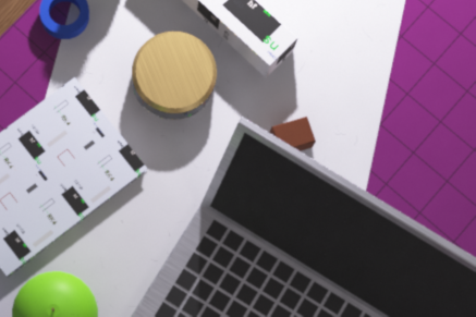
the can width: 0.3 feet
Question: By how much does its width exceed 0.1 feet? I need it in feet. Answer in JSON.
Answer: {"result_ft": 0.2}

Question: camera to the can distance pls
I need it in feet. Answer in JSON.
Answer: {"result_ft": 5.4}

